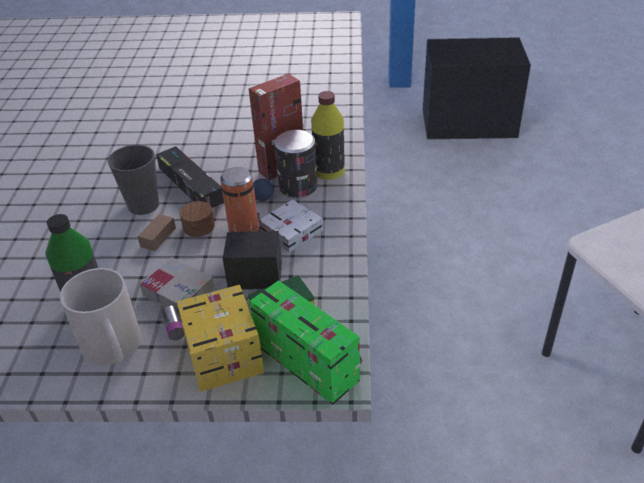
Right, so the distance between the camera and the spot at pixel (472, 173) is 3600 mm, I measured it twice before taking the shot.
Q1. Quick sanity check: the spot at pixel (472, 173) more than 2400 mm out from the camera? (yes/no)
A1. yes

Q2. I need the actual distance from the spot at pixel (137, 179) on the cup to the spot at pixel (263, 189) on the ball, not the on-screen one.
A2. roughly 278 mm

